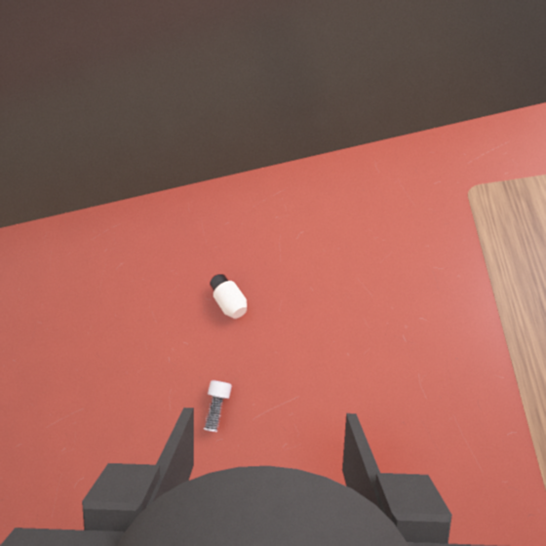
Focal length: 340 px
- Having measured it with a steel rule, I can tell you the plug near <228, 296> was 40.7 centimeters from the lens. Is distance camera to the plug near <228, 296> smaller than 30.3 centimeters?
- no
